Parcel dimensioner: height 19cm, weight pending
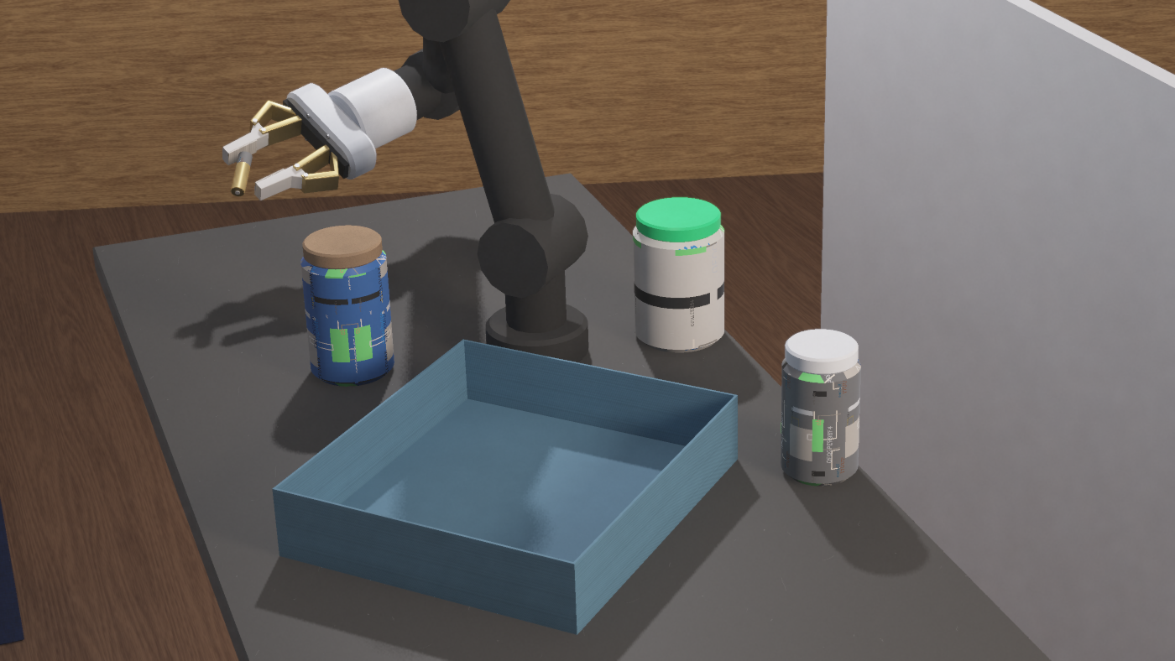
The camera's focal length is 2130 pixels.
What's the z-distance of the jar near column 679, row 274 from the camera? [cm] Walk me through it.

Real span ≈ 8.6 cm
Opposite edges: (634, 274), (723, 274)
Apparent span = 723 - 634 = 89 px
Depth = focal length · real span / apparent span = 2130 · 8.6 / 89 = 205.8 cm
